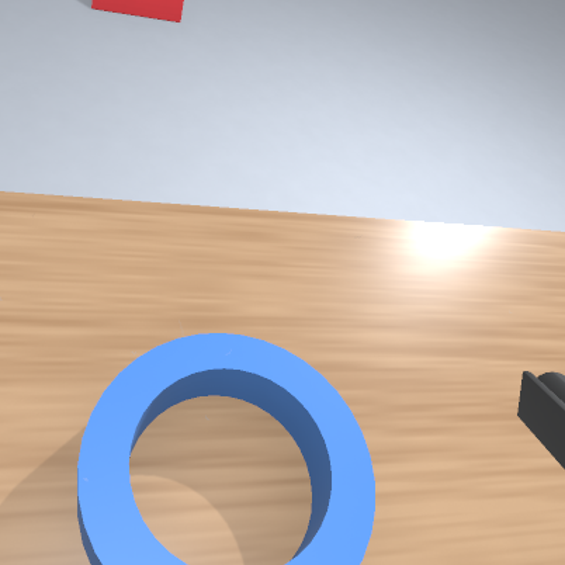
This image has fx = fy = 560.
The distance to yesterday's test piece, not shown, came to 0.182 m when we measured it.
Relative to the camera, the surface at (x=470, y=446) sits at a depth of 0.271 m.
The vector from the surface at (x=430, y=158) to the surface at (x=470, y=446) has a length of 1.592 m.
